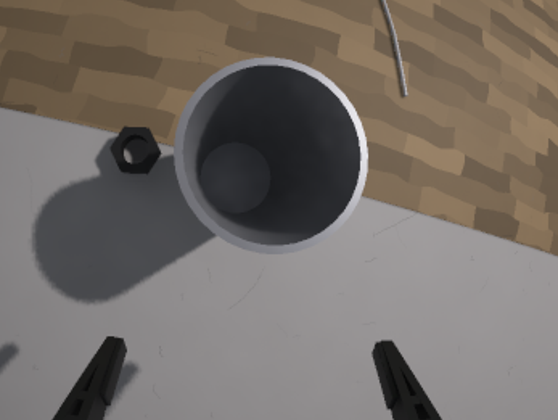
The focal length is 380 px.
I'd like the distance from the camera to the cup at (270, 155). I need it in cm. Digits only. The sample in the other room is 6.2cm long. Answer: 21.9
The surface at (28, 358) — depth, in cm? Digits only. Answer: 19.5
